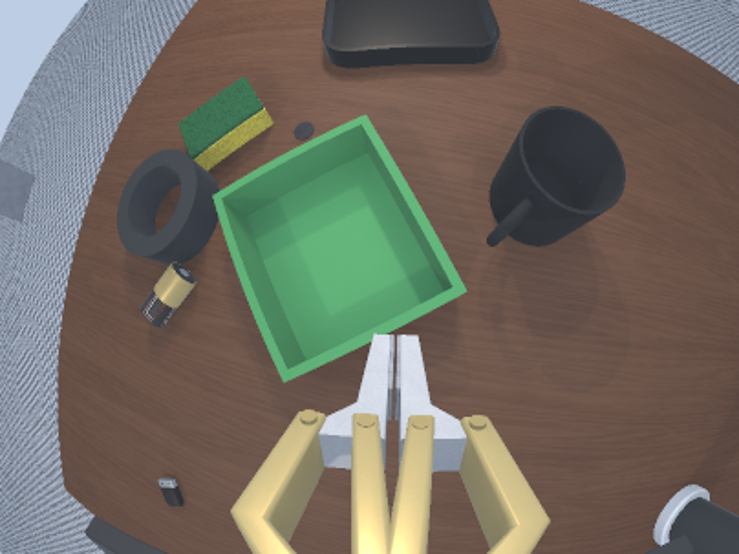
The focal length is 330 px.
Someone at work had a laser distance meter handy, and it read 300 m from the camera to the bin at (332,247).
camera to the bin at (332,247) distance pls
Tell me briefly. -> 300 m can't be right. It looks like about 300 millimeters.
